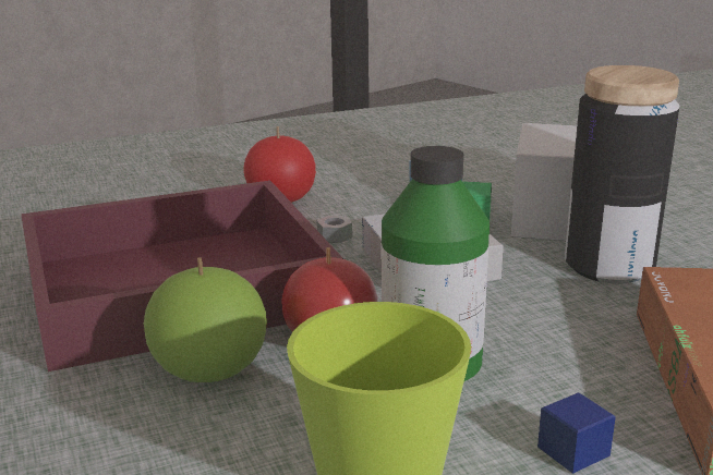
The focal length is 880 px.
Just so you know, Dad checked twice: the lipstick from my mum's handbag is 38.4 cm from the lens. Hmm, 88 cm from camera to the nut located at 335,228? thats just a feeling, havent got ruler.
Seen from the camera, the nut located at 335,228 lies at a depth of 71.2 cm.
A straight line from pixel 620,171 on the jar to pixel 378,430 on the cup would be 31.1 cm long.
